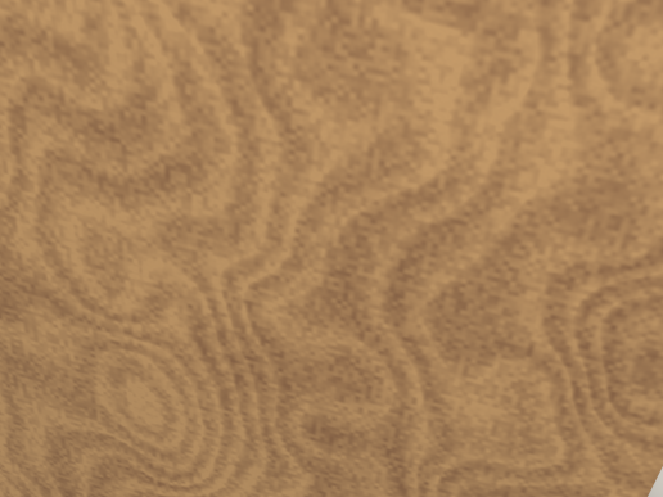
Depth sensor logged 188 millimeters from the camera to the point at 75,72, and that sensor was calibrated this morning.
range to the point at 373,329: 208 millimeters
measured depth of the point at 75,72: 188 millimeters
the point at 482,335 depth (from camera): 200 millimeters
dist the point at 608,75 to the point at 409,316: 66 millimeters
